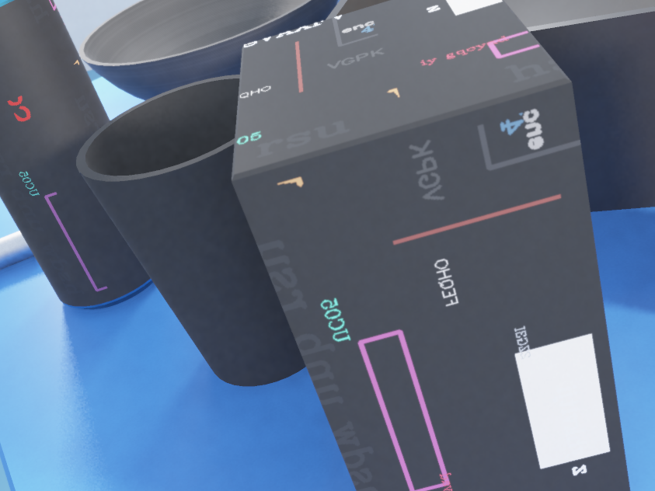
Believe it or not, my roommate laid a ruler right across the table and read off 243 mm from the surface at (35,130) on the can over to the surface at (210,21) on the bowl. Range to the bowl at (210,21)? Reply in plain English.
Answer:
It's 479 mm away.
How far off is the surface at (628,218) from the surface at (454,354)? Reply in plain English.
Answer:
I get 125 mm.
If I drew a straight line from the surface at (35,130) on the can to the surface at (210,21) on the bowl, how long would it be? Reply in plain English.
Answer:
It's 243 mm.
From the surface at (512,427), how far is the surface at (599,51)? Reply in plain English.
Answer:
I get 118 mm.
